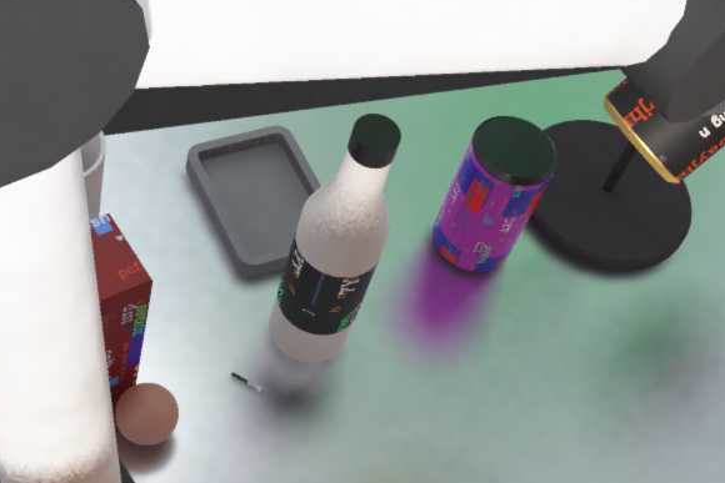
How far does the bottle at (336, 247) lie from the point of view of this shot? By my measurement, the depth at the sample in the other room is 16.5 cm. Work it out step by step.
Physical size ≈ 5.8 cm
Opposite edges: (299, 224), (382, 251)
Size in pixels = √((382 − 299)² + (251 − 224)²) = 87 px
Focal length ≈ 1330 px
Distance from the camera = focal length × physical size / size in pixels = 1330 × 5.8 / 87 = 88.7 cm
